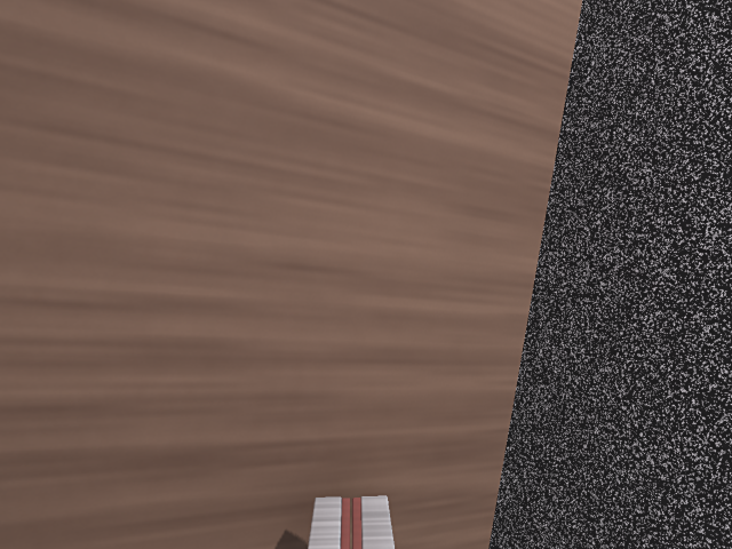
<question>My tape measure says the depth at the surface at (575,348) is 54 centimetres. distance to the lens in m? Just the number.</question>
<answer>0.54</answer>
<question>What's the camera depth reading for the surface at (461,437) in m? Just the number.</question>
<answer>0.173</answer>
